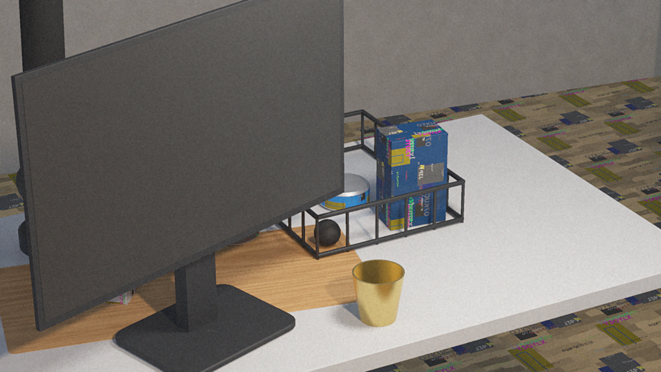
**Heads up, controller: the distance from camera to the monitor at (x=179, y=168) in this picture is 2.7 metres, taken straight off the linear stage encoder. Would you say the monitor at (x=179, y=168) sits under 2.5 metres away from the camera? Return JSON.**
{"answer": false}

